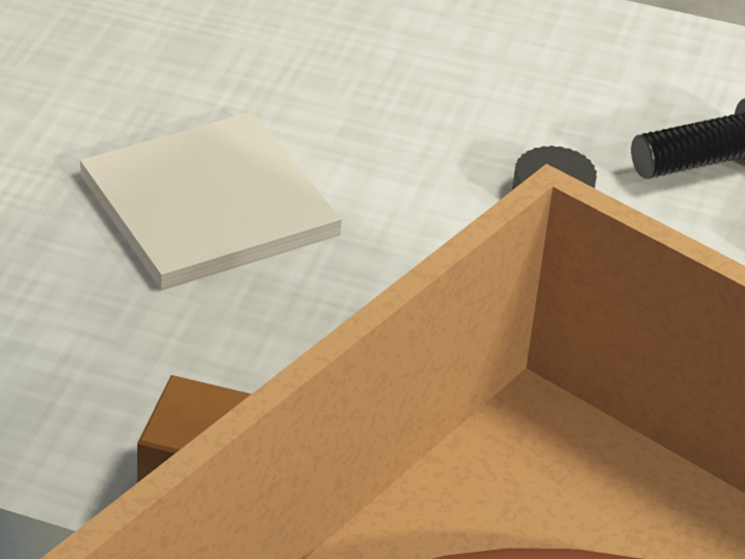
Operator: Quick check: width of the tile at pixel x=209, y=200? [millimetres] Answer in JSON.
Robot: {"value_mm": 68}
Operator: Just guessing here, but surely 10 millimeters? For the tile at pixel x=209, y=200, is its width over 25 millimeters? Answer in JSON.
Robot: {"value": true}
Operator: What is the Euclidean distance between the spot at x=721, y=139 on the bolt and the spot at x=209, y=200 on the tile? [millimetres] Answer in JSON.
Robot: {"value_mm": 175}
